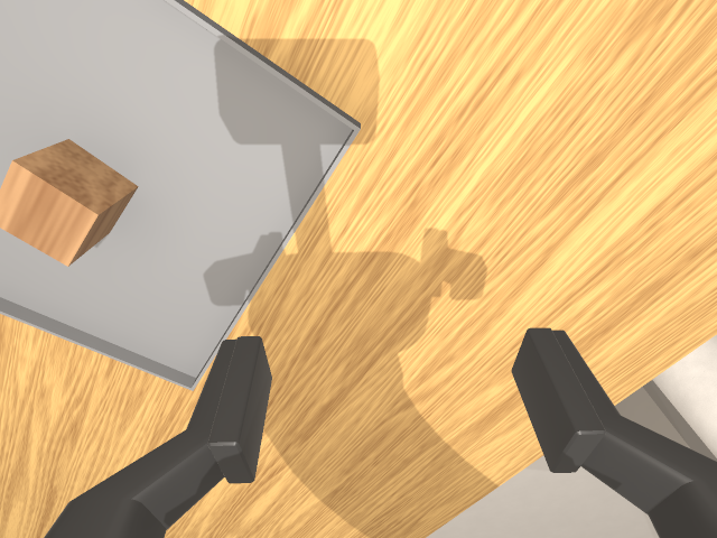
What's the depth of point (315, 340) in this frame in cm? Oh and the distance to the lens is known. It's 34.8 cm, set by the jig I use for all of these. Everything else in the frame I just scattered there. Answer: 34.8 cm
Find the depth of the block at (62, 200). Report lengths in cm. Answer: About 22.4 cm
